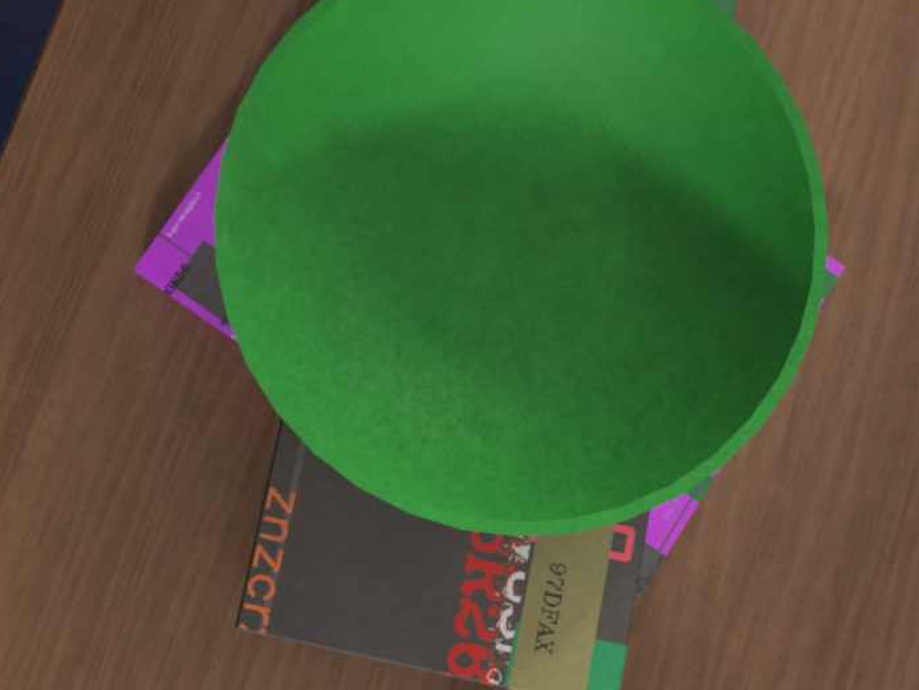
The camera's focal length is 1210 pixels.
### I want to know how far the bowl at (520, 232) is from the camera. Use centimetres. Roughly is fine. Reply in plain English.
Estimated at 31 centimeters.

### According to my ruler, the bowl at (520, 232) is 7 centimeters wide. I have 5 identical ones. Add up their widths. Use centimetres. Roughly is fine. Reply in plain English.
That comes to 35 centimeters.

